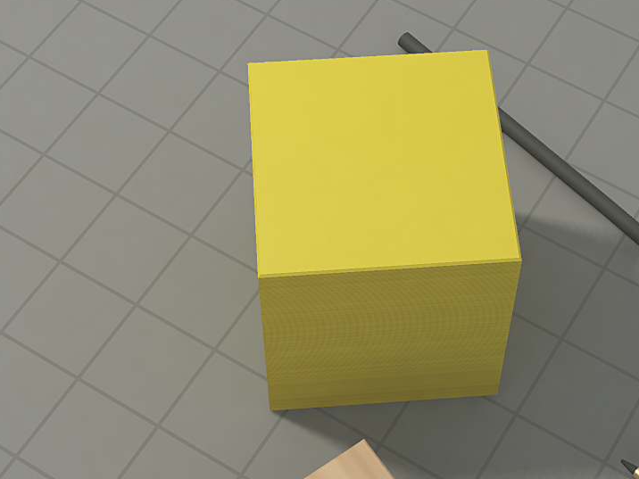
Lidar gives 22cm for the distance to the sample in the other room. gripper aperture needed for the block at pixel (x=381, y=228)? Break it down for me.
Distance ≈ 33.7 cm
Edges: (256, 237), (515, 221)
Size in pixels = √((515 - 256)² + (237 - 221)²) = 259 px
Focal length ≈ 1580 px
True size = distance × size in pixels / focal length = 33.7 × 259 / 1580 = 5.5 cm
